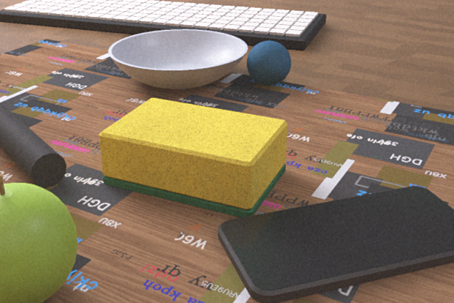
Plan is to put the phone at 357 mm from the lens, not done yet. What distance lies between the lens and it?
That's 325 mm.
